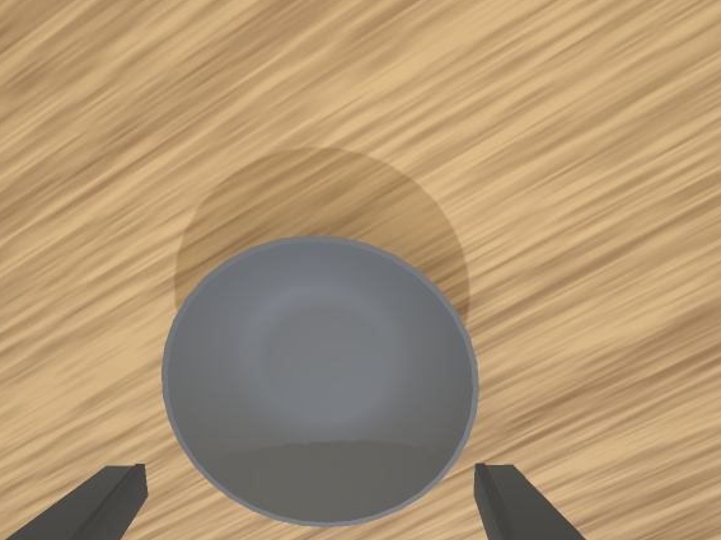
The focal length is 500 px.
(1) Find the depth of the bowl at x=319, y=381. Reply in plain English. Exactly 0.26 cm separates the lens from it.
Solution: It looks closer to 27.6 cm, so I'd double-check that 0.26 cm.
